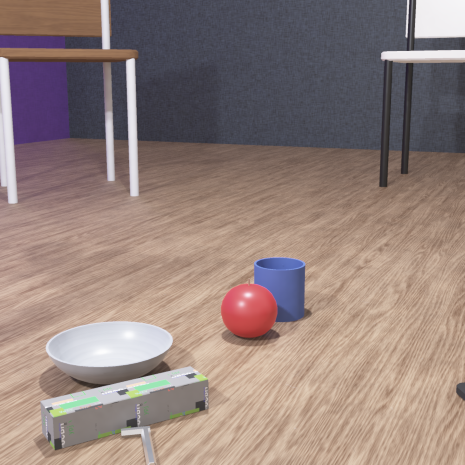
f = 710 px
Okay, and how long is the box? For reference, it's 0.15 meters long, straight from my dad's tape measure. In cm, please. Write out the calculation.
Physical span ≈ 15.0 cm (as stated)
So the length is 15.0 cm.
